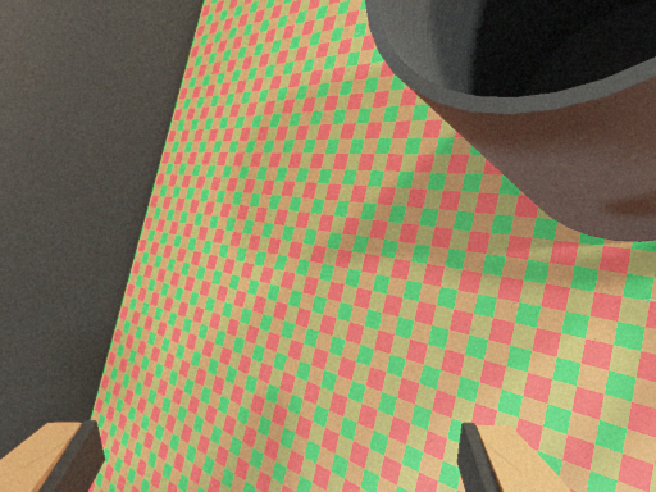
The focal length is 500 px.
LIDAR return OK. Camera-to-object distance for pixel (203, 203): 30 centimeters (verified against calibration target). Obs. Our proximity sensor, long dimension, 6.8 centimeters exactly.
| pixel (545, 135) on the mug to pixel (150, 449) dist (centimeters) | 27 |
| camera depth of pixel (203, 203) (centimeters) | 30 |
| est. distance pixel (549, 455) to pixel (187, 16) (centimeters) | 57 |
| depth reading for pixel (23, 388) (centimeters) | 49 |
